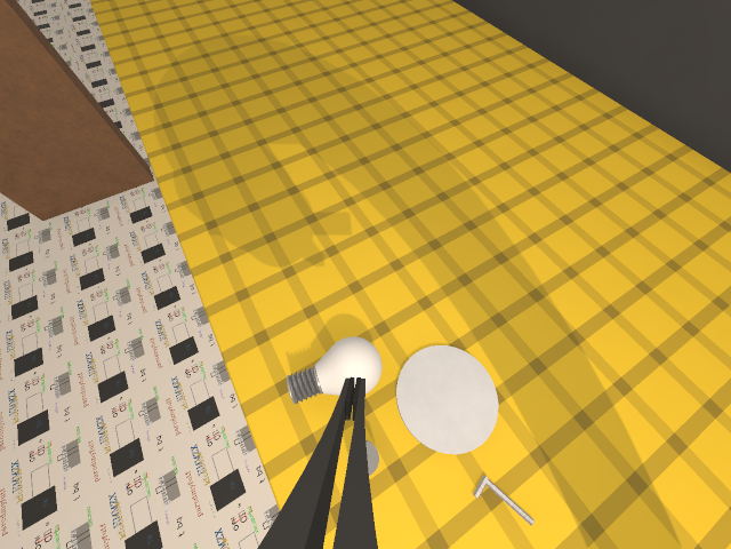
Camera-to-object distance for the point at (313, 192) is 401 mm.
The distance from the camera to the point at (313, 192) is 401 mm.
